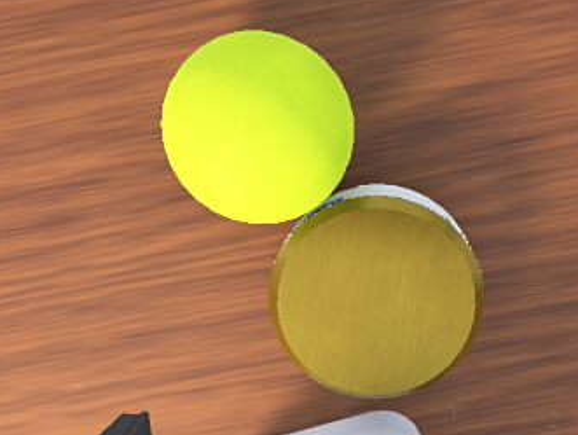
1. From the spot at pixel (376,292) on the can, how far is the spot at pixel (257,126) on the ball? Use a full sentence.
As the crow flies, the spot at pixel (376,292) on the can to the spot at pixel (257,126) on the ball is 8 cm.
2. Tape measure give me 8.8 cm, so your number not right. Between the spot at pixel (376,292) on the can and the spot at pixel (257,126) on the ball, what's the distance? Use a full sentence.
In the real scene, the spot at pixel (376,292) on the can and the spot at pixel (257,126) on the ball are separated by 8.8 cm, point to point.
